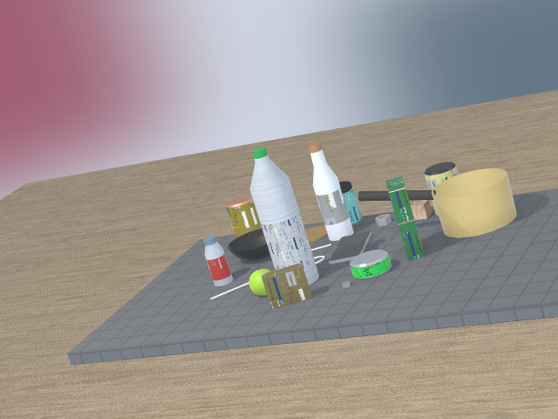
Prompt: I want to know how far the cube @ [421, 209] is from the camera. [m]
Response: about 3.38 m

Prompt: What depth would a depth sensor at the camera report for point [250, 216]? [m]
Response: about 3.57 m

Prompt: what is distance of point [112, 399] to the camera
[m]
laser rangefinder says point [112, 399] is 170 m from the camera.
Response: 170 m can't be right. It looks like about 5.48 m.

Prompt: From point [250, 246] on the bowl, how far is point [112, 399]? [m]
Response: about 2.12 m

